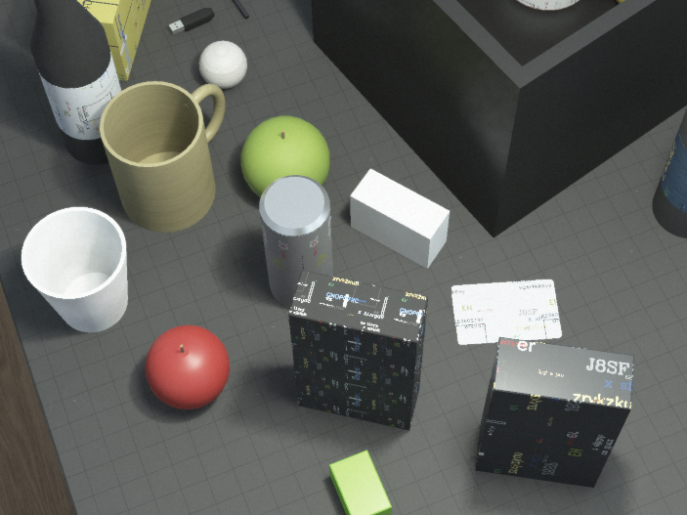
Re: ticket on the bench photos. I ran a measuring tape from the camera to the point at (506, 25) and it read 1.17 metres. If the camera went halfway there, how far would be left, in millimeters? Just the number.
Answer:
585
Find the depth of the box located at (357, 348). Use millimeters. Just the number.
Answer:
889
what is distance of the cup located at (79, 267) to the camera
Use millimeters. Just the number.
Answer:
1050
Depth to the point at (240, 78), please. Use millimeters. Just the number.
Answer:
1127
